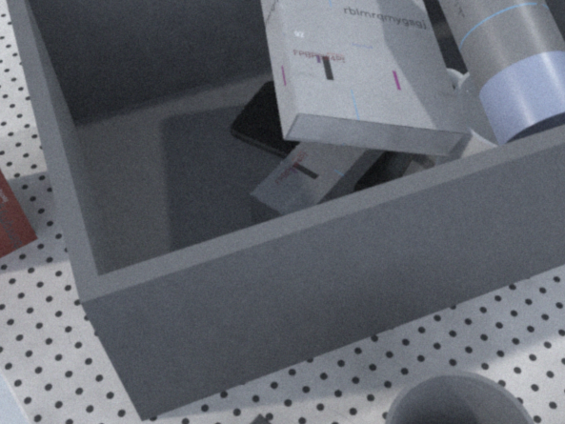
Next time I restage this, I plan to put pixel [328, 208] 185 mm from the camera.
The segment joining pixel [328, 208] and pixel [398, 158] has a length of 240 mm.
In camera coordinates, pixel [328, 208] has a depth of 370 mm.
